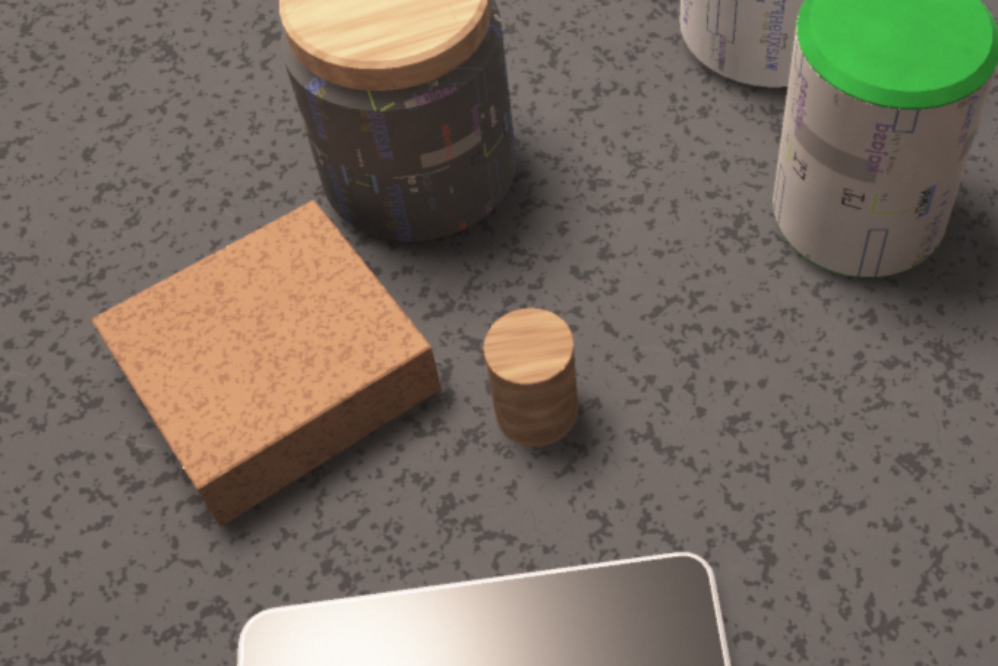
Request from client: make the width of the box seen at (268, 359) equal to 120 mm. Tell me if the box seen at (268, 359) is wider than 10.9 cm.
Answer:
no
